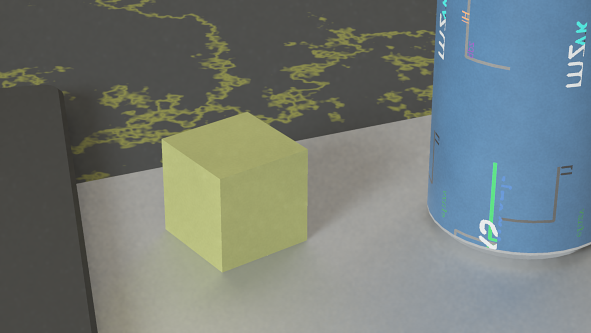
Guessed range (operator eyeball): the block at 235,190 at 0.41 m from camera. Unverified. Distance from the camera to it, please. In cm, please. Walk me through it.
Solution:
Actual size: about 5.0 cm
Edge pixels: (164, 195), (307, 189)
Size in pixels = sqrt((307 - 164)^2 + (195 - 189)^2) = 143 px
Focal length: about 1510 px
Distance from the camera = focal length * actual size / size in pixels = 1510 * 5.0 / 143 = 52.8 cm
